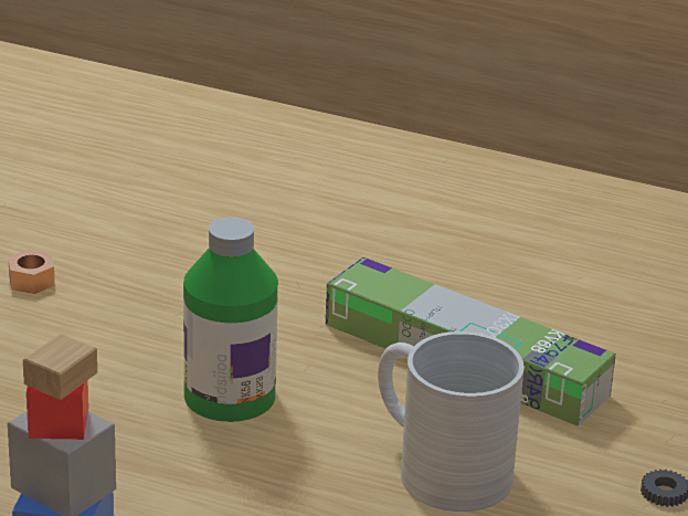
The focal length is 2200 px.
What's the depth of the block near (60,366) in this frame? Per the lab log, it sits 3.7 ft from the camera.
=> 3.7 ft
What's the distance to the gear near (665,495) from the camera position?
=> 4.1 ft
